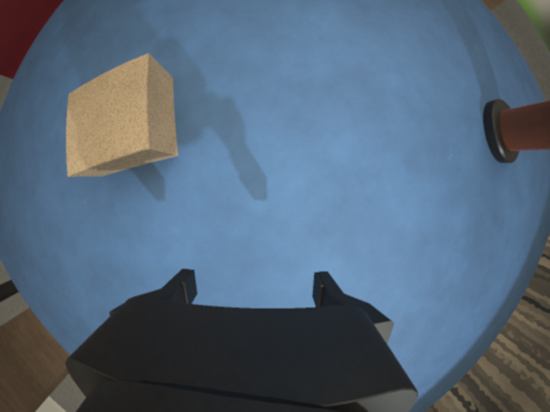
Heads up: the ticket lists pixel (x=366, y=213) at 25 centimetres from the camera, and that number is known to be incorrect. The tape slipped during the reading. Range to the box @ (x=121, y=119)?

12.2 centimetres

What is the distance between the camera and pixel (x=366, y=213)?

18.7 centimetres

